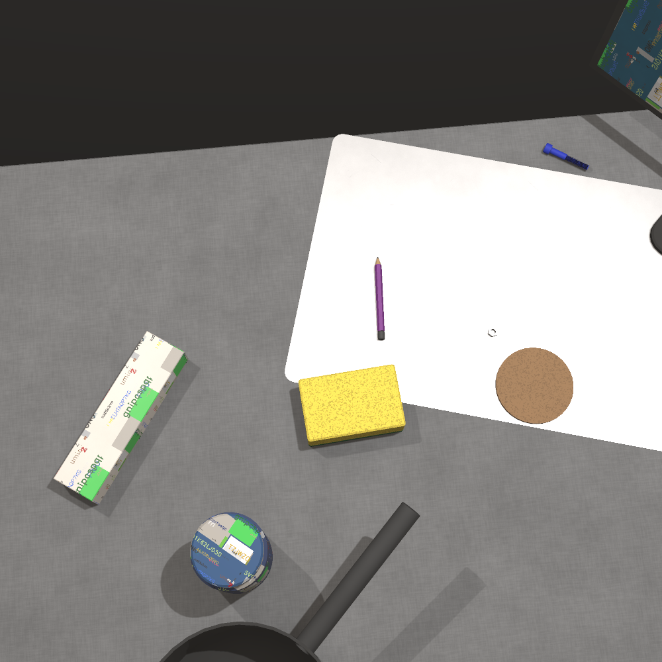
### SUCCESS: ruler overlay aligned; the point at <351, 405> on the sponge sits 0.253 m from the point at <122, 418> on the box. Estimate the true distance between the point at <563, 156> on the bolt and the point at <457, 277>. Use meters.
Approx. 0.201 m.

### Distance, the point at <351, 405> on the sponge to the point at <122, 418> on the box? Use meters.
0.253 m.

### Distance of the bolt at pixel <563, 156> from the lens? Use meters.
Approx. 1.263 m.

